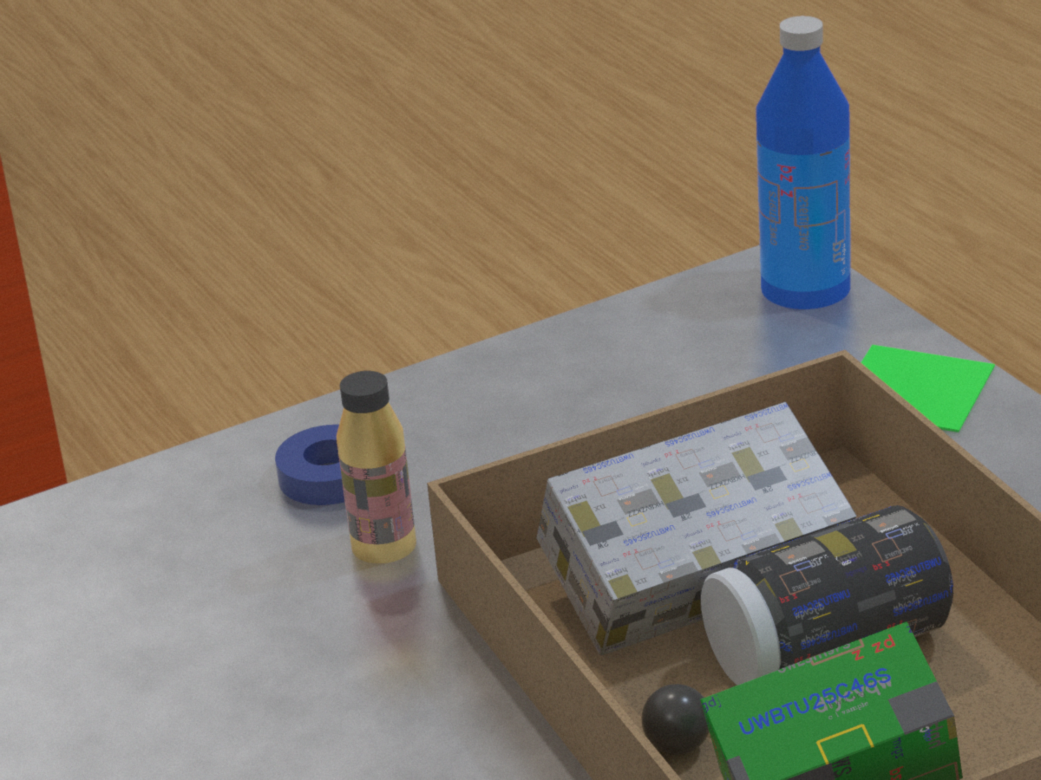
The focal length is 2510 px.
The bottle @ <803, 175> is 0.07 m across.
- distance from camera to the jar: 1.53 m
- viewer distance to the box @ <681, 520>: 1.6 m
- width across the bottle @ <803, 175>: 0.07 m
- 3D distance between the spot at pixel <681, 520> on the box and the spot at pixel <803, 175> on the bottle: 0.41 m
